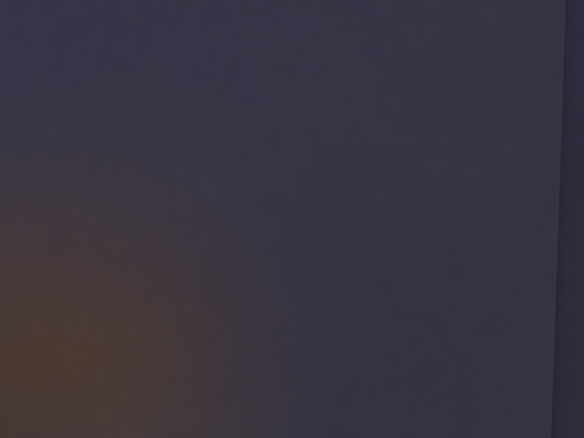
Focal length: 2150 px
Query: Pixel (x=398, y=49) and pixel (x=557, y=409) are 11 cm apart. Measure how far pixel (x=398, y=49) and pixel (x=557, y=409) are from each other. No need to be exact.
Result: 11 cm
